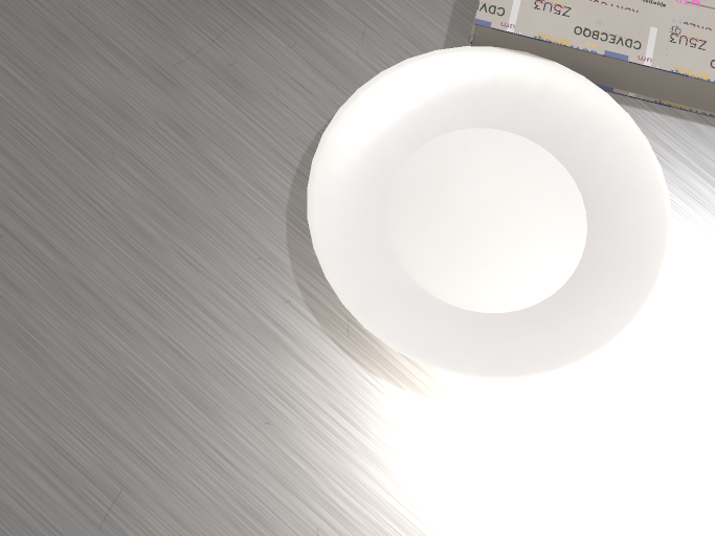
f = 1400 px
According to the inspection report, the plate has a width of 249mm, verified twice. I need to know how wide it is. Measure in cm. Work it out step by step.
True size = 24.9 cm, as given
No estimate is needed, so the answer is 24.9 cm.
